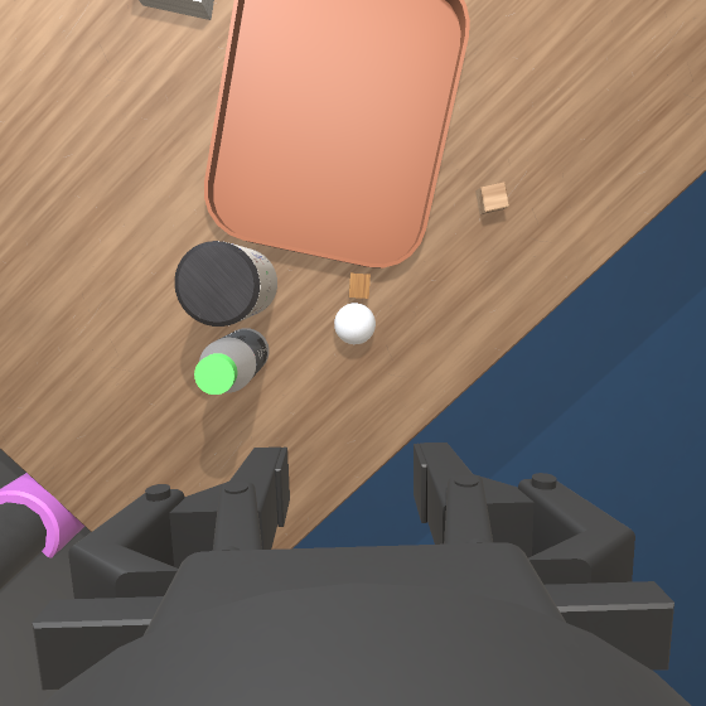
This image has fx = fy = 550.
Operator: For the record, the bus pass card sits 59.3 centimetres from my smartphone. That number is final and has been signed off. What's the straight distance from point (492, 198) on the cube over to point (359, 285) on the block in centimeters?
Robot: 14.7 centimetres
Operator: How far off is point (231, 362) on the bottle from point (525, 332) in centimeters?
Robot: 30 centimetres
